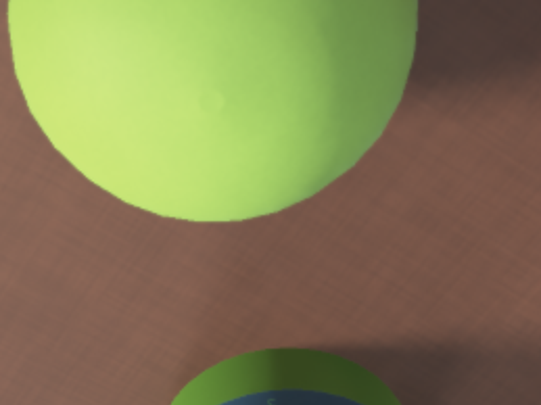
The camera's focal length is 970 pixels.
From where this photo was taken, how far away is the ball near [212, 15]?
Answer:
0.126 m
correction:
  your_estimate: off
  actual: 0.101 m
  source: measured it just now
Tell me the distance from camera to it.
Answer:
0.101 m
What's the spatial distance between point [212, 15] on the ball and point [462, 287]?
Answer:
0.099 m
